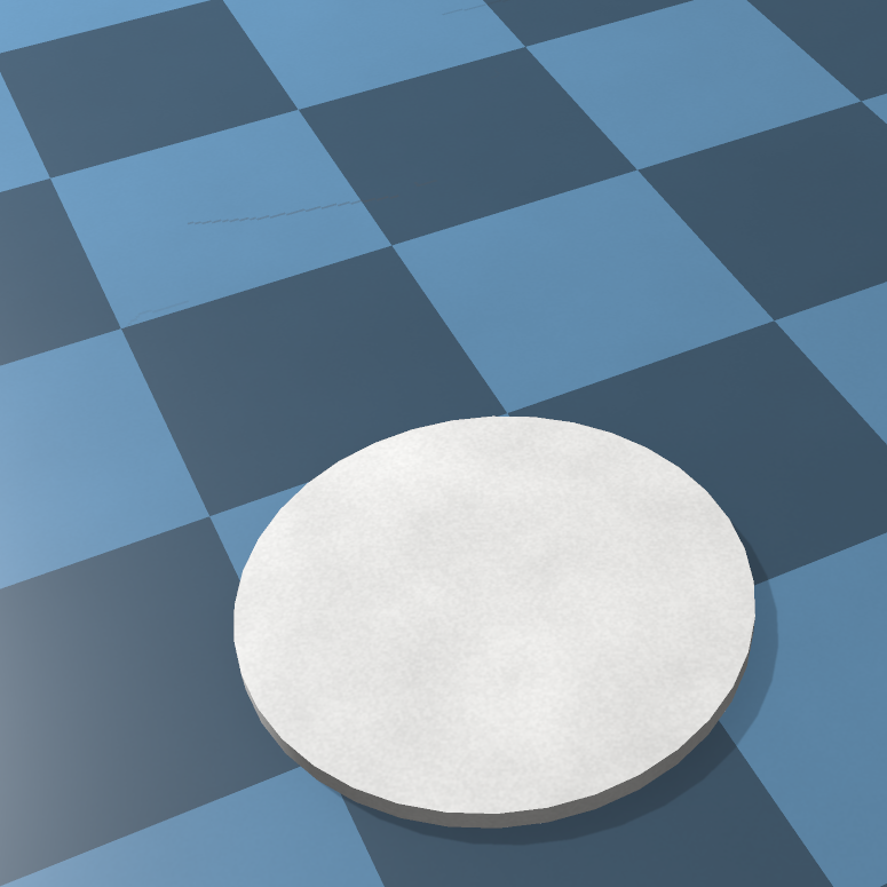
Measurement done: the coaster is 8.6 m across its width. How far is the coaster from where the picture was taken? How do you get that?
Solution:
8.6 m can't be right, so I'll go by the picture.
Actual size ≈ 8.6 cm
Opposite edges: (235, 622), (753, 622)
Size in pixels = 753 - 235 = 518 px
Focal length ≈ 1590 px
Distance = focal length * actual size / size in pixels = 1590 * 8.6 / 518 = 26.4 cm
